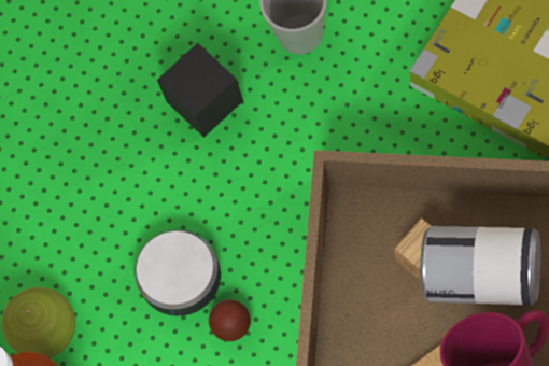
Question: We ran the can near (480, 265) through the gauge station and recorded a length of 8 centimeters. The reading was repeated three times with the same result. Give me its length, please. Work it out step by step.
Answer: Actual span ≈ 8.0 cm (from the question)
There's nothing to calculate: the length is 8.0 cm.
